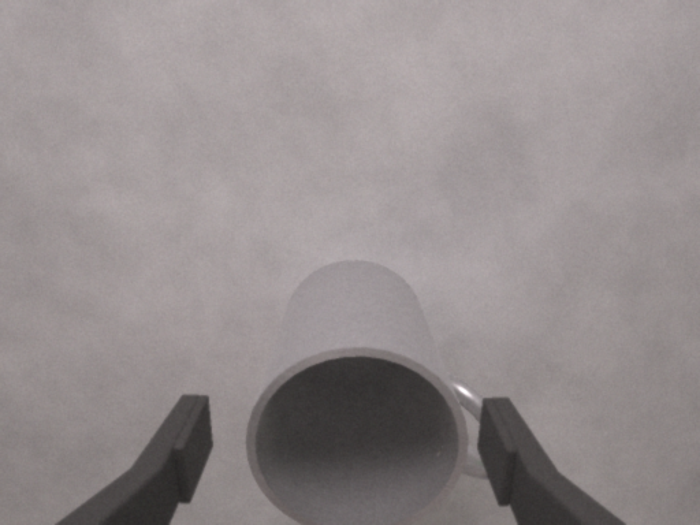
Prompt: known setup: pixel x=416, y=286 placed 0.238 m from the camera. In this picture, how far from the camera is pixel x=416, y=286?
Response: 0.238 m.

